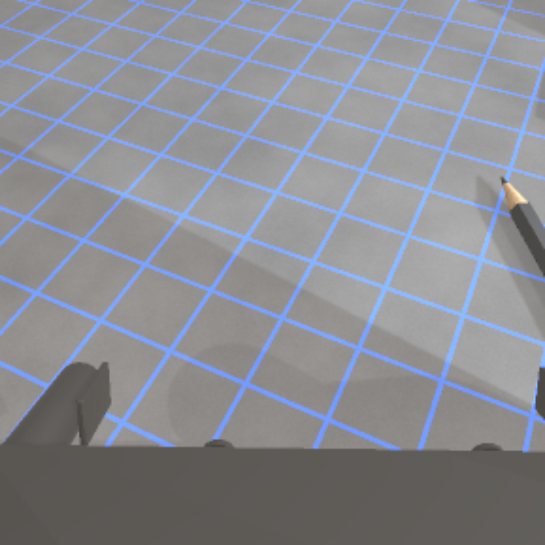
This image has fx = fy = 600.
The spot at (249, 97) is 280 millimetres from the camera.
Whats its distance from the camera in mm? The depth is 280 mm.
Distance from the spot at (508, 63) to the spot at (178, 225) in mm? I get 190 mm.
